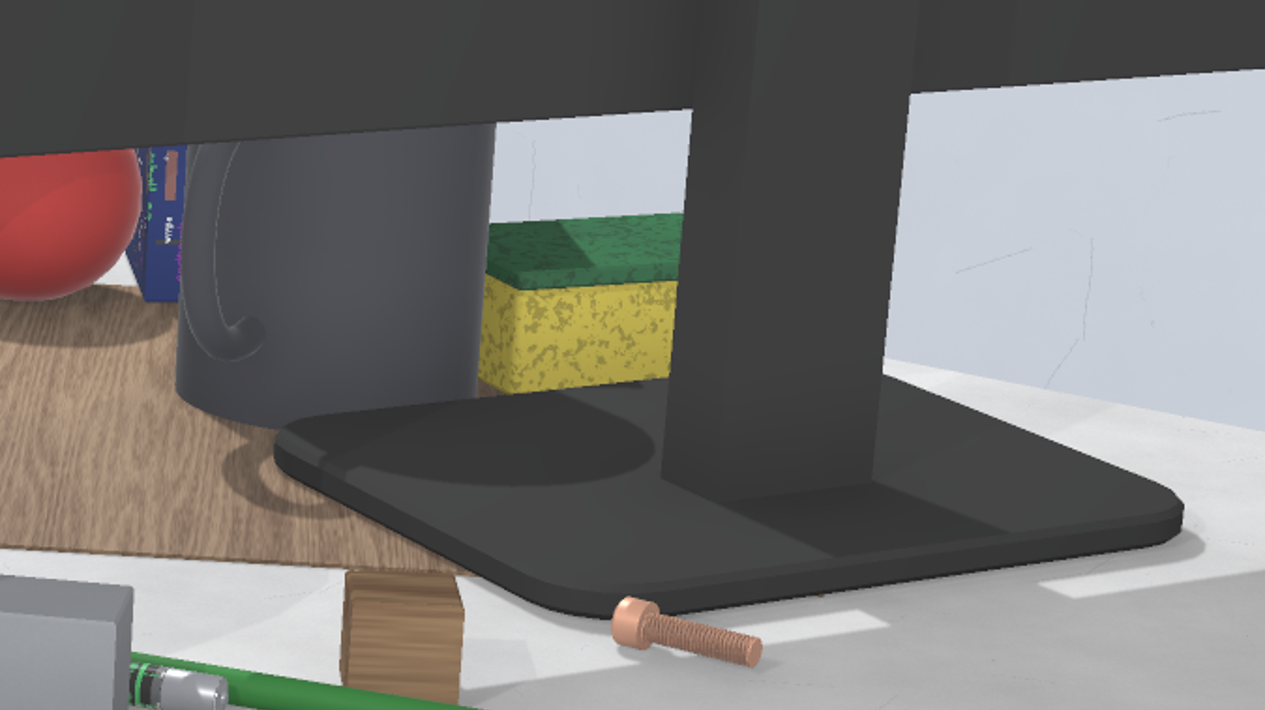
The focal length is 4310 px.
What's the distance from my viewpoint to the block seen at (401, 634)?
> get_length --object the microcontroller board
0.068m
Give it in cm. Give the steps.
Real span ≈ 2.9 cm
Edge pixels: (341, 631), (461, 639)
Apparent span = √((461 - 341)² + (639 - 631)²) = 120 px
Distance from the camera = focal length × real span / apparent span = 4310 × 2.9 / 120 = 104.2 cm
